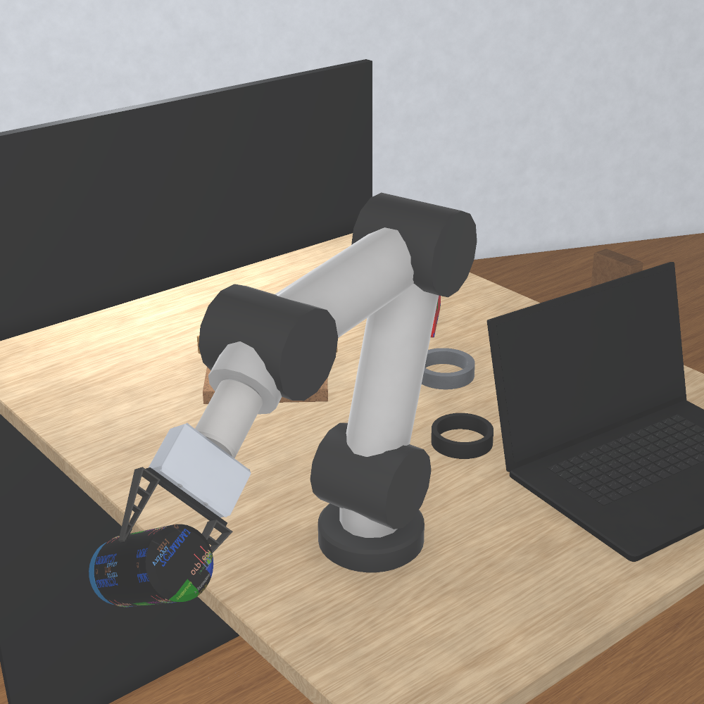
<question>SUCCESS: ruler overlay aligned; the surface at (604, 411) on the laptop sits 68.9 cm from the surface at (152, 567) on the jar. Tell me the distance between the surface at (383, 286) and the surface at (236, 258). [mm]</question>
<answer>It comes to 815 millimetres.</answer>
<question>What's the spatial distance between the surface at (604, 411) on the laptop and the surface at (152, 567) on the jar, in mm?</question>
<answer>According to the information above, 689 millimetres.</answer>
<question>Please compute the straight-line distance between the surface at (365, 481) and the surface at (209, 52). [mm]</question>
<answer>2359 millimetres</answer>
